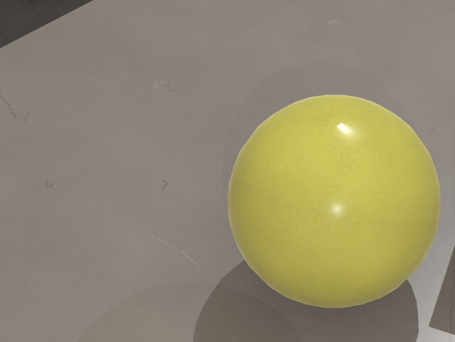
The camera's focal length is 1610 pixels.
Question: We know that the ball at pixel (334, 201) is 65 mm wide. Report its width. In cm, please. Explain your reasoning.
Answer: Actual size ≈ 6.5 cm, as given
No estimate is needed, so the answer is 6.5 cm.
